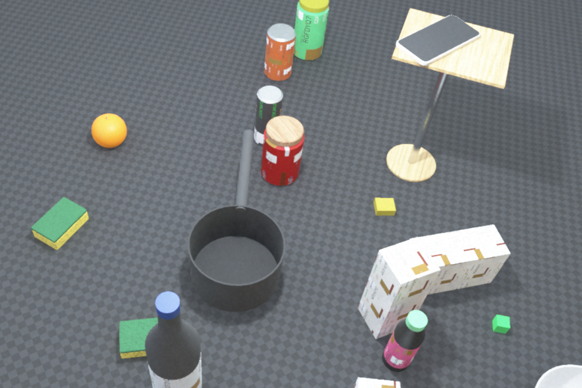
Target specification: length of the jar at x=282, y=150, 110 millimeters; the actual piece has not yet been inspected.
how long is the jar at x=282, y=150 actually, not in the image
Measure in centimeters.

14.2 centimetres

